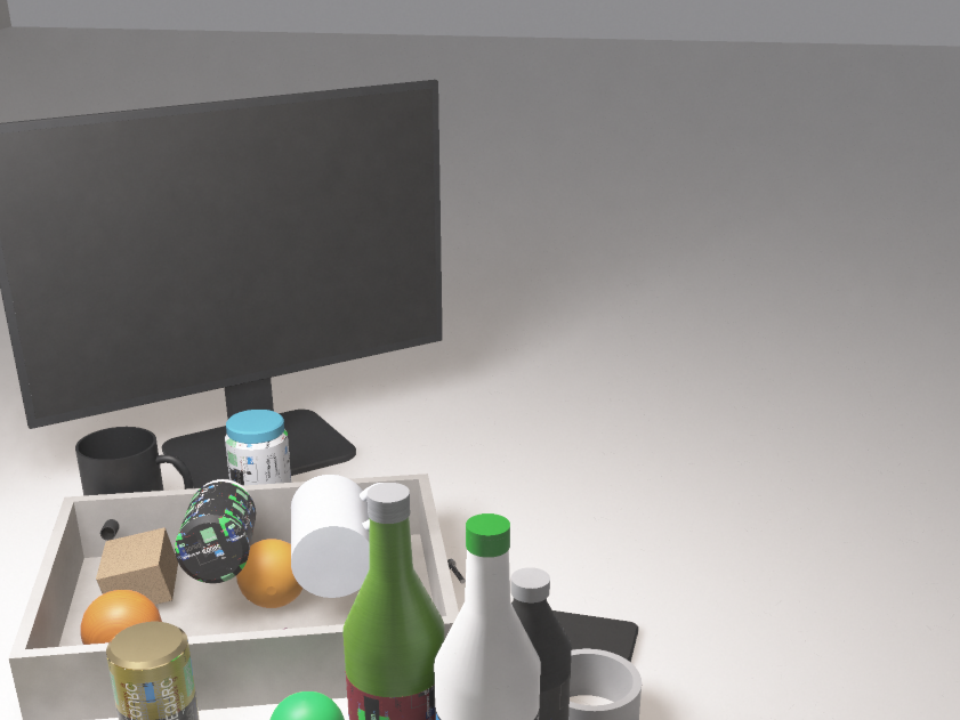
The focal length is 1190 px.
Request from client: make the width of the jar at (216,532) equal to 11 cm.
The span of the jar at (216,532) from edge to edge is 6.6 cm.
